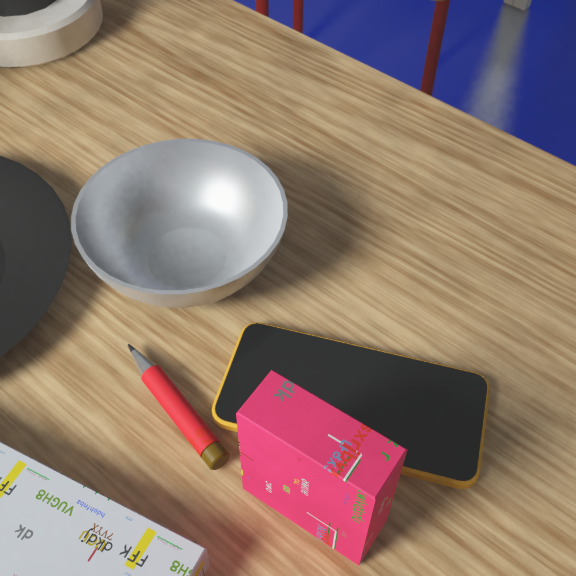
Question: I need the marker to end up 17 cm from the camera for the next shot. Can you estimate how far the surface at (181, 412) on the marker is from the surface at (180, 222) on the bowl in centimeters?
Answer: About 16.3 cm, straight-line.

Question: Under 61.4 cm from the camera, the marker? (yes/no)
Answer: Yes

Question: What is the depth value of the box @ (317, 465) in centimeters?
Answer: The box @ (317, 465) sits about 34.4 cm away.

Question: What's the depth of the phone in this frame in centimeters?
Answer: It's 45.8 cm away.

